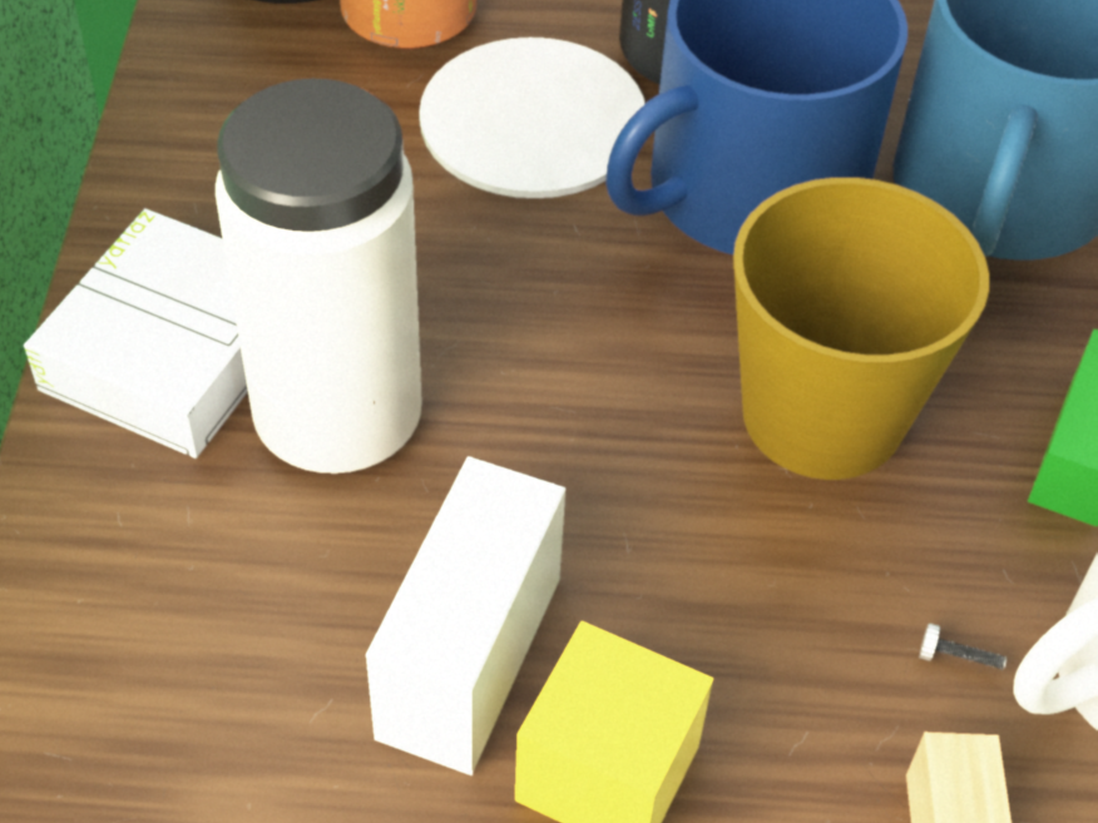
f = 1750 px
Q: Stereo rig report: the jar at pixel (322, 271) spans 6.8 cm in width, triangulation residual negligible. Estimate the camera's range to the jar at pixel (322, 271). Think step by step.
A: True size = 6.8 cm (as stated)
Opposite edges: (230, 282), (415, 268)
Size in the image = sqrt((415 - 230)**2 + (282 - 268)**2) = 186 px
Depth = focal length * true size / size in the image = 1750 * 6.8 / 186 = 64.0 cm
